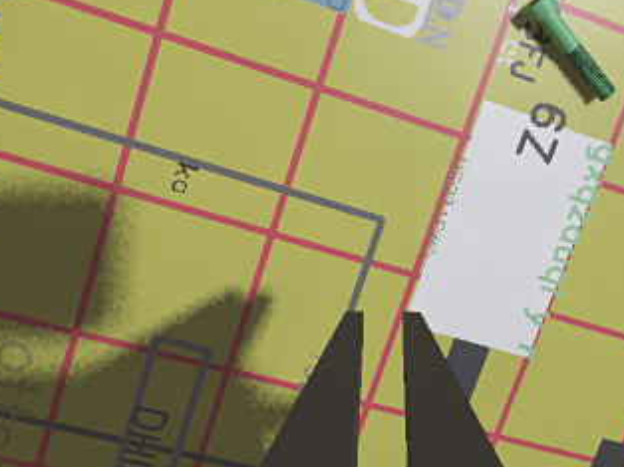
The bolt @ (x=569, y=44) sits 131 mm from the camera.
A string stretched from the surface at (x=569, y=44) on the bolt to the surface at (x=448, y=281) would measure 82 mm.
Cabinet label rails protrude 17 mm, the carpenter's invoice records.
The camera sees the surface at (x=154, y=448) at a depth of 182 mm.
